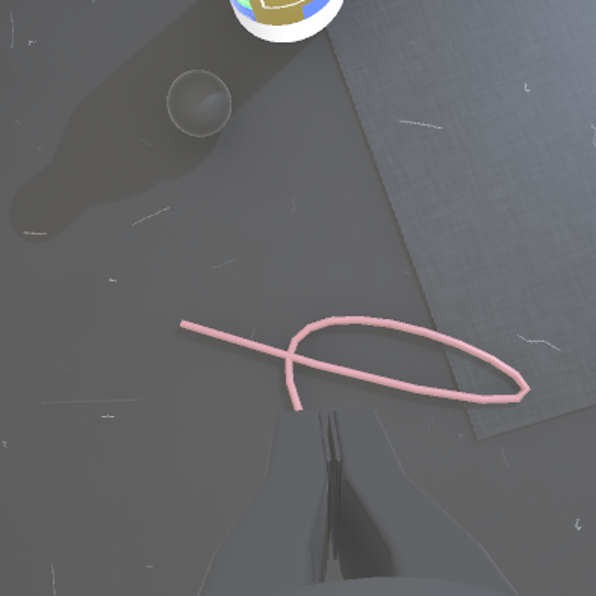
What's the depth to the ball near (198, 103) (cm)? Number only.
27.3
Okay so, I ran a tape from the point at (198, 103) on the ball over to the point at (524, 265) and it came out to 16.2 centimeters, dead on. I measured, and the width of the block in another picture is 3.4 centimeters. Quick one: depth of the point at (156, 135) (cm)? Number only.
30.5
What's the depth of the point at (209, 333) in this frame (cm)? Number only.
28.2
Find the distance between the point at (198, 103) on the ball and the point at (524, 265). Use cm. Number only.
16.2
